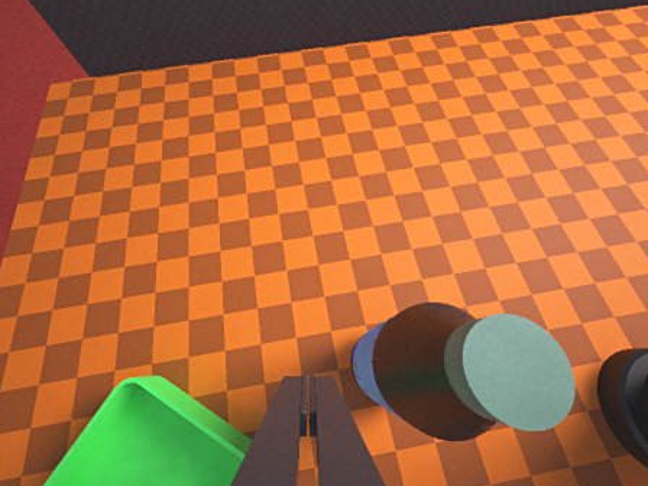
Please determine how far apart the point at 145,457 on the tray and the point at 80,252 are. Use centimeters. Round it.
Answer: 20
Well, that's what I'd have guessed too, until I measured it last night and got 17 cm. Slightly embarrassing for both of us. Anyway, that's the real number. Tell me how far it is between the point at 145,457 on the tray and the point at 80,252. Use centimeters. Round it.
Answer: 17
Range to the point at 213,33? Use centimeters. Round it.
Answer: 38
